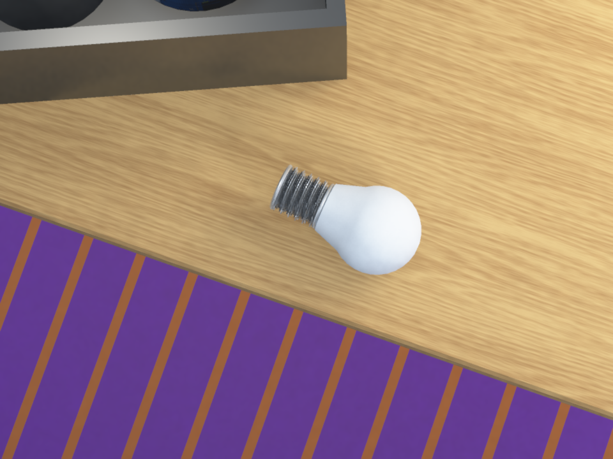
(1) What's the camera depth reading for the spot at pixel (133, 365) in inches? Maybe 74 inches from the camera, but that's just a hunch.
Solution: Approximately 66.8 inches.
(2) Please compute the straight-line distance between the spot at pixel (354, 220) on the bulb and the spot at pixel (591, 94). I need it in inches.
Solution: Approximately 5.9 inches.
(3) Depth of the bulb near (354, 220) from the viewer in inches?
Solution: Approximately 33.6 inches.
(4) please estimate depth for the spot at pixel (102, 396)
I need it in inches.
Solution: Approximately 66.6 inches.
